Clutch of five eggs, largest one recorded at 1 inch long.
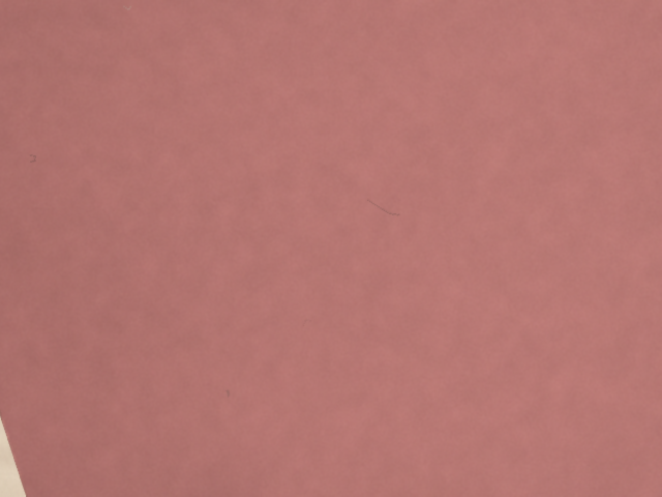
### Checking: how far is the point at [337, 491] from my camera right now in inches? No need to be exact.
8

